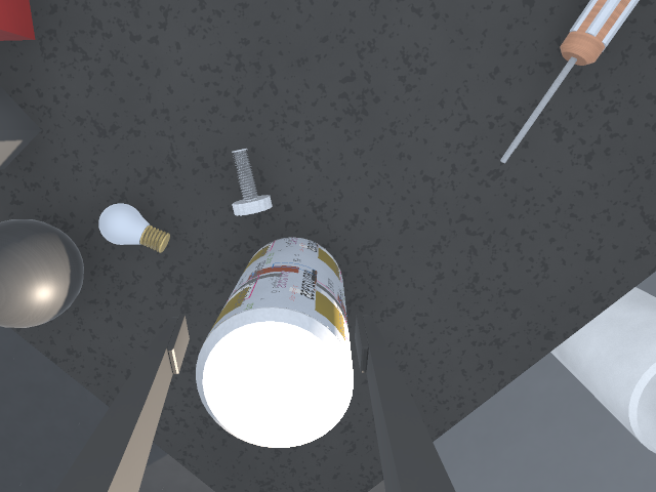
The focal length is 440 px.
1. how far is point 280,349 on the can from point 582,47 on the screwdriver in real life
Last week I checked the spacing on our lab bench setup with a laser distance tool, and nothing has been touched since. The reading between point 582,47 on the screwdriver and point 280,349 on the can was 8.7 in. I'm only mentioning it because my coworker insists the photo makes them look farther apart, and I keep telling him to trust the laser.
Point 582,47 on the screwdriver and point 280,349 on the can are 8.7 in apart.
